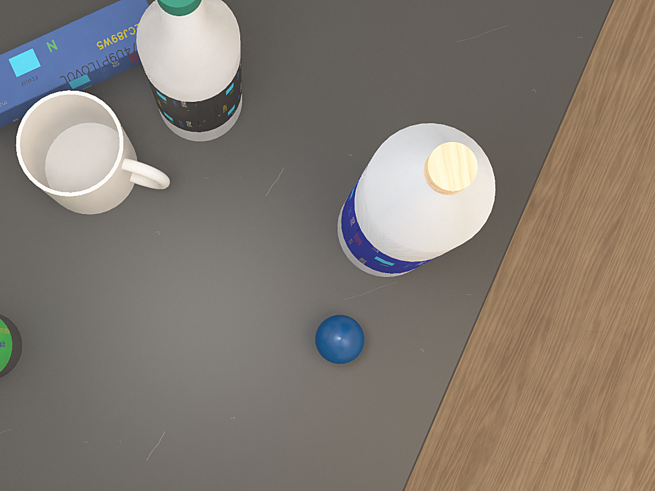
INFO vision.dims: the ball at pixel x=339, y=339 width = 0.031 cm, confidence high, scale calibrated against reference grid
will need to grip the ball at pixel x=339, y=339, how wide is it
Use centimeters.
That 0.031 cm doesn't fit this picture. I'd estimate 4.1 cm.
